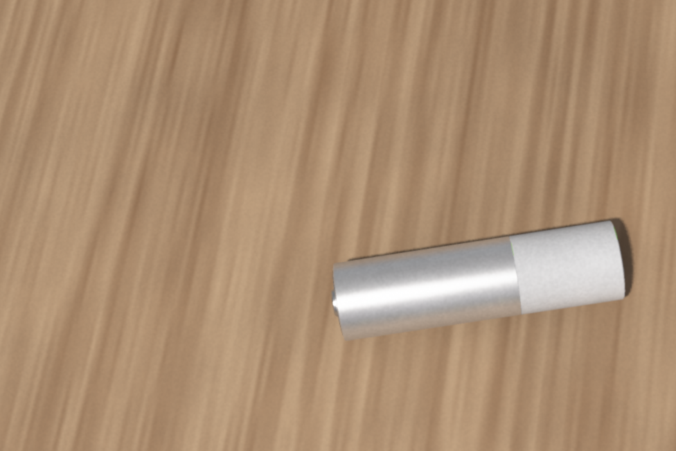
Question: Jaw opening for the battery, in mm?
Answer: 18 mm

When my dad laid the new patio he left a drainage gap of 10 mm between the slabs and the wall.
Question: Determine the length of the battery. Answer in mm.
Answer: 65 mm

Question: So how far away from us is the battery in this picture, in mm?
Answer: 308 mm

